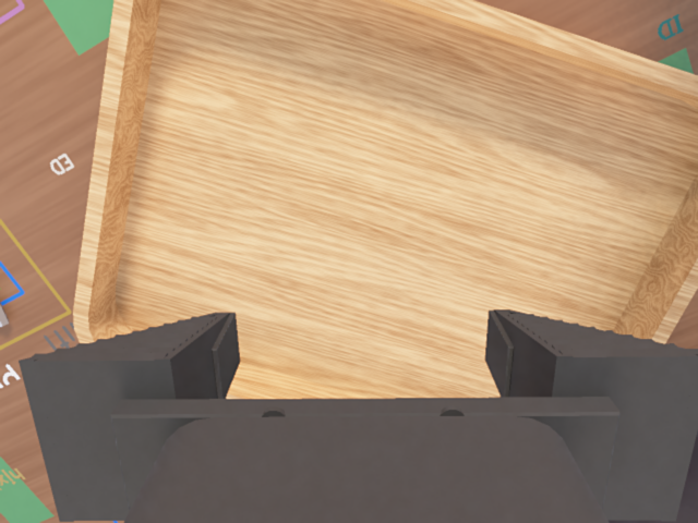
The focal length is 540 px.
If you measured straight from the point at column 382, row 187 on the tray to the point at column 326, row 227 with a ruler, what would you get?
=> About 4 centimetres.
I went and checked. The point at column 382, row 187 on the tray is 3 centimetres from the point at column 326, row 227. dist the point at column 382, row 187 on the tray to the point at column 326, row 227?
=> 3 centimetres.
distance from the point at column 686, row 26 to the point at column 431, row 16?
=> About 10 centimetres.
